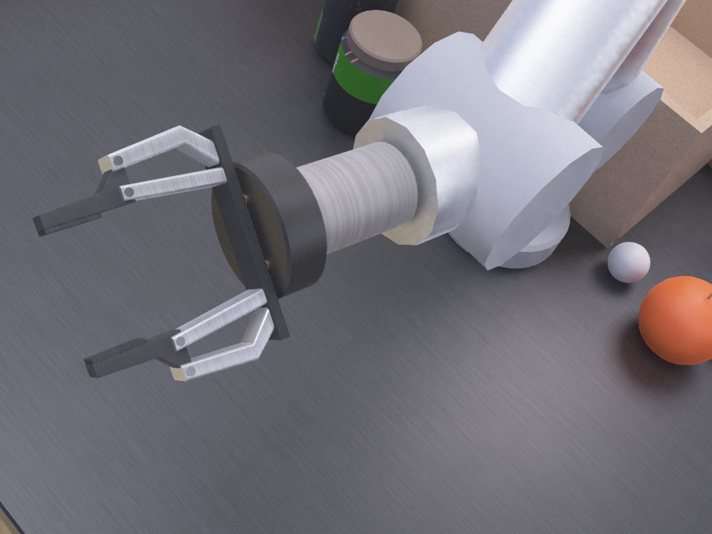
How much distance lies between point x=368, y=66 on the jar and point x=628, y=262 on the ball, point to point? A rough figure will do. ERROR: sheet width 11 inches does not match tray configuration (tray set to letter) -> About 12 inches apart.
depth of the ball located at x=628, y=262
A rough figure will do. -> Roughly 34 inches from the viewpoint.
